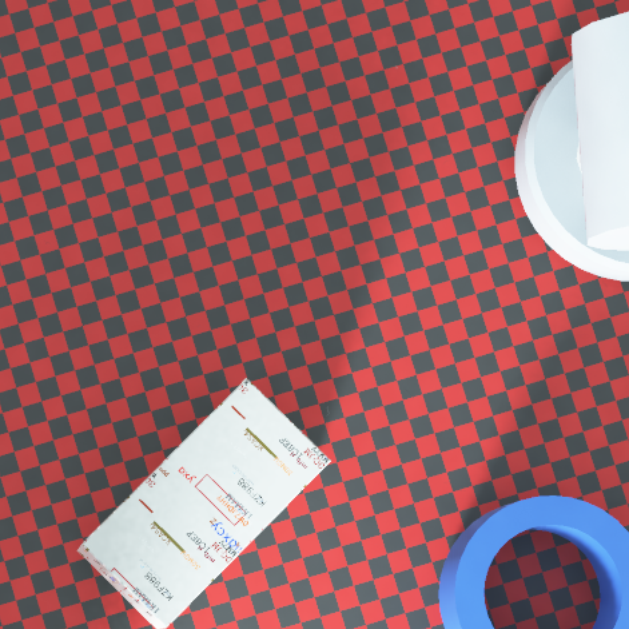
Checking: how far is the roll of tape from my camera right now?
It's roughly 1.33 metres from the lens.
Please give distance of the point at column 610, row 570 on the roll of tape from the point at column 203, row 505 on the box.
My estimate is 0.24 metres.
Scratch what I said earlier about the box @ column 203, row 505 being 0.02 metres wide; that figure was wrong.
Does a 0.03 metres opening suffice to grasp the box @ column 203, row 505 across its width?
nope
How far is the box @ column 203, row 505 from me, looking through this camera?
1.29 metres.
